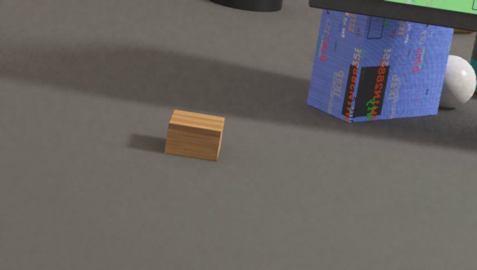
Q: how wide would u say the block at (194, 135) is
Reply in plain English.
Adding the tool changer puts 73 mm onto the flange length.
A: My estimate is 32 mm.
